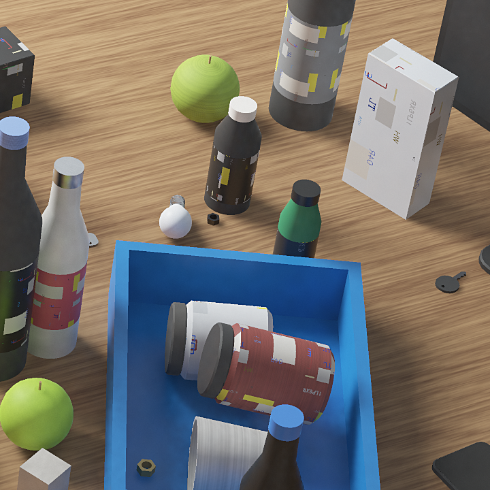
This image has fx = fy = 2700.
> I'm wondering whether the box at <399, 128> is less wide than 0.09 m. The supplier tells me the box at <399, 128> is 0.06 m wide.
yes
